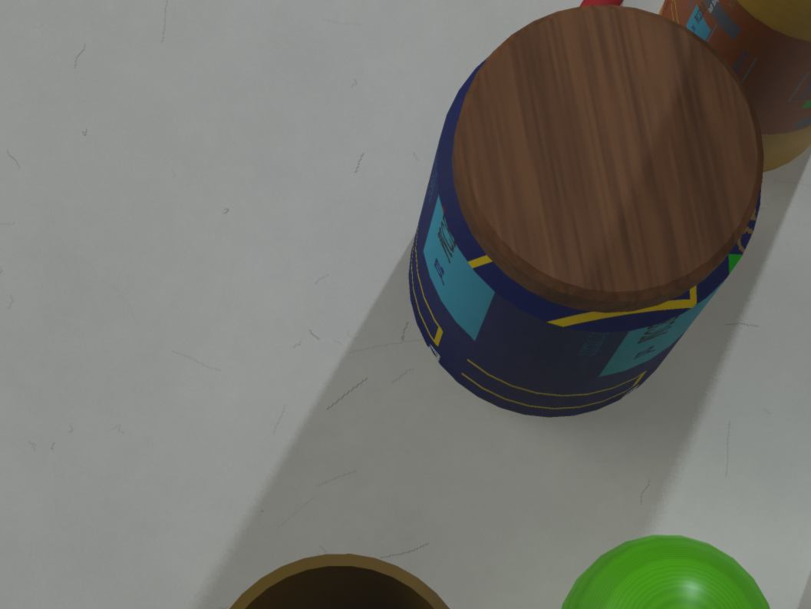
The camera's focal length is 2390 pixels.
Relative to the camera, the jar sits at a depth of 57.6 cm.
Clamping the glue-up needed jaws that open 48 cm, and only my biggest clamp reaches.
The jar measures 8 cm across.
